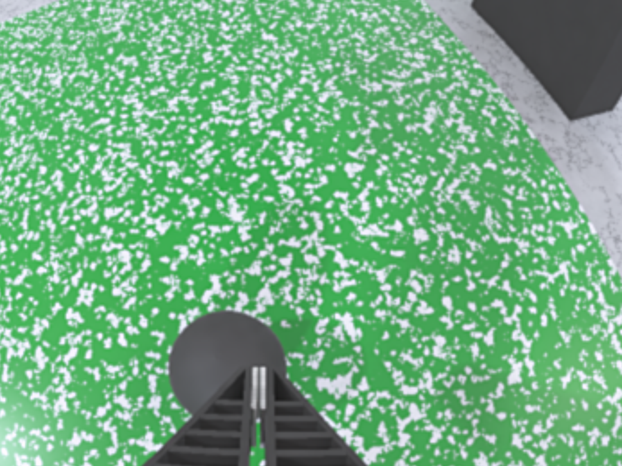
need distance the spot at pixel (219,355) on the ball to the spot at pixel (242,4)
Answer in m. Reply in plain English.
Close to 0.31 metres.
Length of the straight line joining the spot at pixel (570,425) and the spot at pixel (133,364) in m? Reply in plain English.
Approximately 0.23 metres.
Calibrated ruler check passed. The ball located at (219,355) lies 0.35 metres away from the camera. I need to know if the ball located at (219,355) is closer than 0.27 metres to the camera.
no
